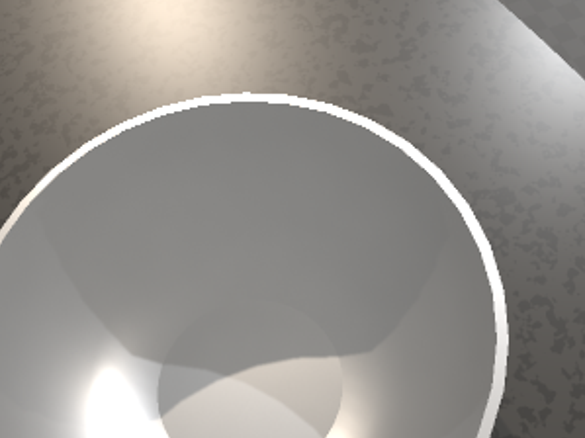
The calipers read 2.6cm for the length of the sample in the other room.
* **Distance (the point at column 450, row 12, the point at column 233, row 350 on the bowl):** 17cm.
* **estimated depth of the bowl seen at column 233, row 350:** 26cm.
